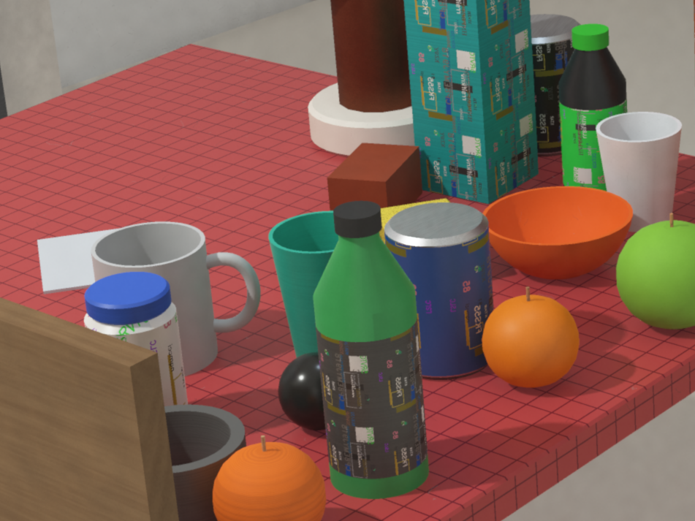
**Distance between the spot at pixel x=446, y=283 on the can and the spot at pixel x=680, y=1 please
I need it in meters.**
approximately 3.03m

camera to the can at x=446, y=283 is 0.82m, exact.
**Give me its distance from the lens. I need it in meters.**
0.82m

